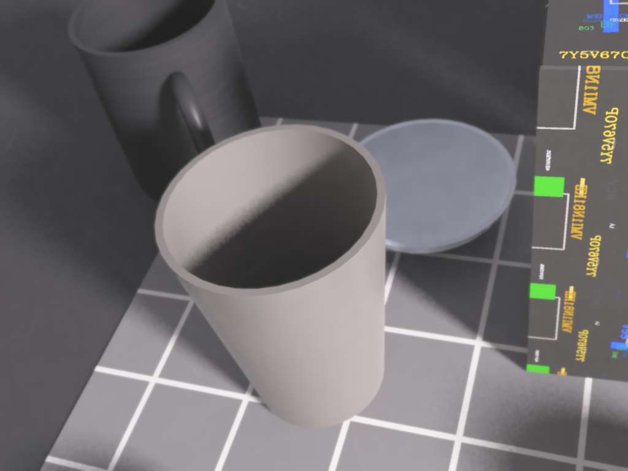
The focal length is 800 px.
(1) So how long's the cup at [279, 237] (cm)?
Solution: Around 12.3 cm.
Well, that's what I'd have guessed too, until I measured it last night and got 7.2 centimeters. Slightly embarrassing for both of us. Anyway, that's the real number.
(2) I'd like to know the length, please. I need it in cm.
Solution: 7.2 cm.
